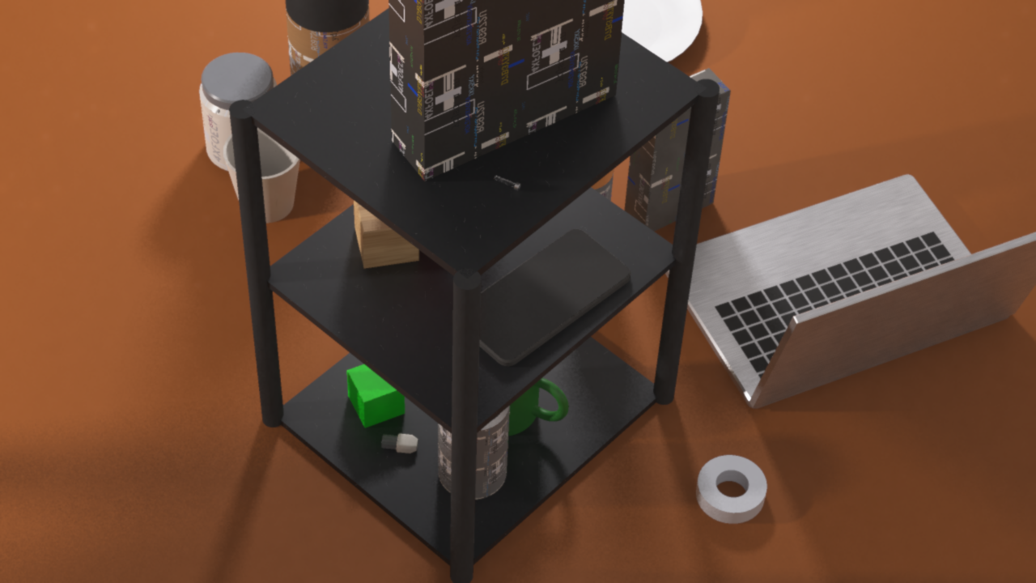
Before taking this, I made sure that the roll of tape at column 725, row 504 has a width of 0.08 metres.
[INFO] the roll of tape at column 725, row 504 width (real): 0.08 metres.
